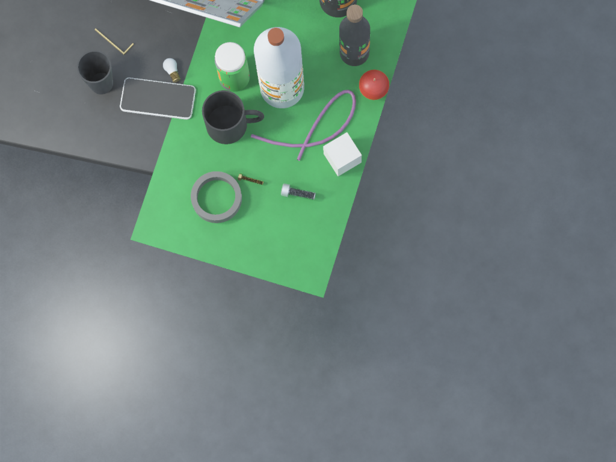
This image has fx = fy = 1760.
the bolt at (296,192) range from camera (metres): 3.44
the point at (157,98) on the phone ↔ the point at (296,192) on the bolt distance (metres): 0.34
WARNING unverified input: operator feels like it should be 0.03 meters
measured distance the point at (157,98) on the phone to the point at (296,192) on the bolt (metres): 0.34
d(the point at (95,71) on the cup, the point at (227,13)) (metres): 0.31
